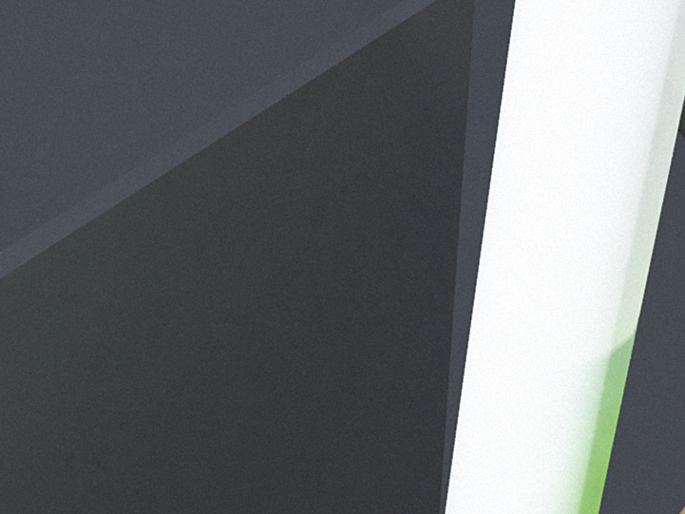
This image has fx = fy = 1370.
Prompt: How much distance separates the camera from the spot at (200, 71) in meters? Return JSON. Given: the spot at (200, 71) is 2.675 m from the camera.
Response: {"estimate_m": 2.675}

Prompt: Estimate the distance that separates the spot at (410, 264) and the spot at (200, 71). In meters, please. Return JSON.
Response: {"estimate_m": 1.538}

